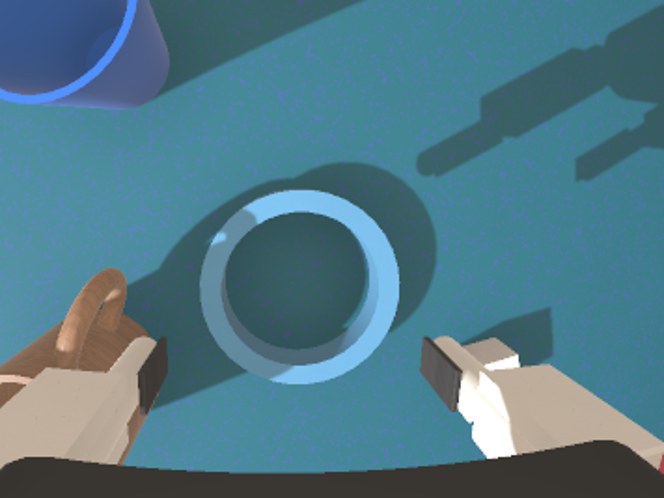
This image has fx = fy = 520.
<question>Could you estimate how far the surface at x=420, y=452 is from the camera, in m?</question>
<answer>0.295 m.</answer>
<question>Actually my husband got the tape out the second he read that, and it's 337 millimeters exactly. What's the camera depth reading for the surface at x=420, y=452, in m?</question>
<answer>0.337 m.</answer>
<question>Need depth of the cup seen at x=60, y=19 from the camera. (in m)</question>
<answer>0.223 m.</answer>
